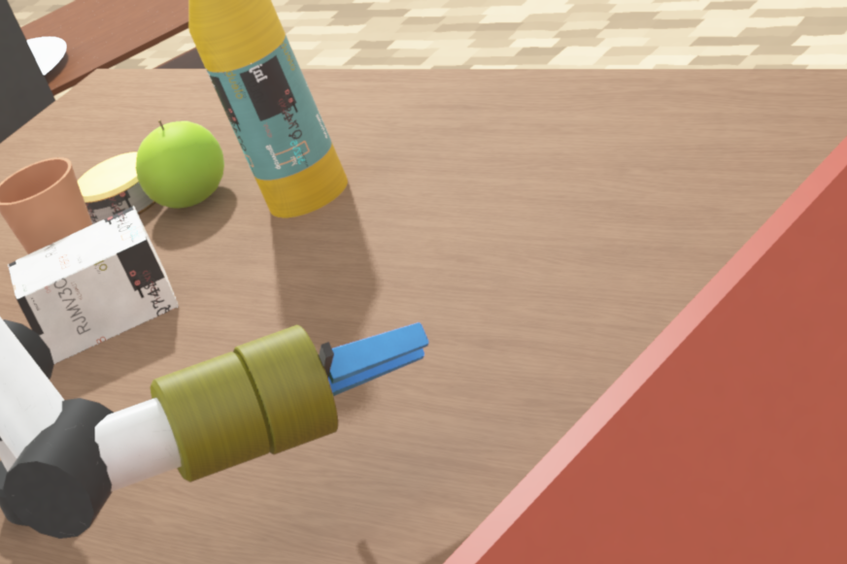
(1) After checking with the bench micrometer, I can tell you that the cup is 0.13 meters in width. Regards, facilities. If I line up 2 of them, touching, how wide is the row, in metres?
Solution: 0.26 meters
